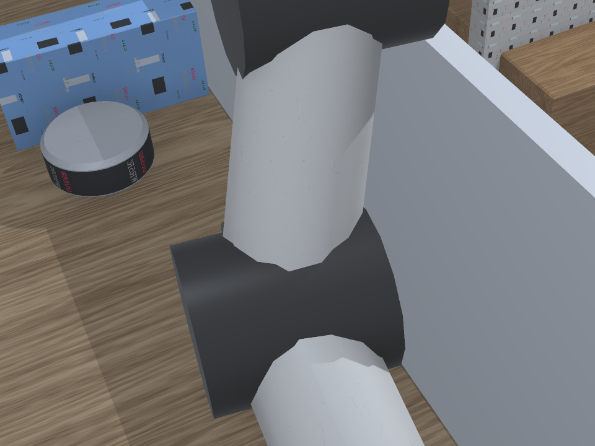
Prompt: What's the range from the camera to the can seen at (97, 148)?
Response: About 67.5 cm.

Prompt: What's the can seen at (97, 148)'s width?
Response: About 8.2 cm.

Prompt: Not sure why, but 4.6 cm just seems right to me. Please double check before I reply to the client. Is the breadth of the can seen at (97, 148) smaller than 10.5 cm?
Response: Yes.

